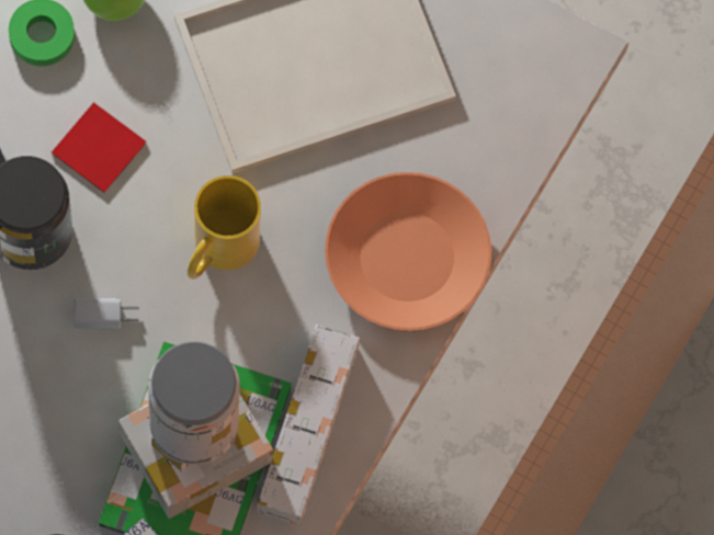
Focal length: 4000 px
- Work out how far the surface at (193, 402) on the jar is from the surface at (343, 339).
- Approx. 29 centimeters.
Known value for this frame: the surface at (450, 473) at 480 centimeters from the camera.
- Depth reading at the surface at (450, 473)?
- 480 centimeters.
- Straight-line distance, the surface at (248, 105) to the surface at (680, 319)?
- Approx. 55 centimeters.
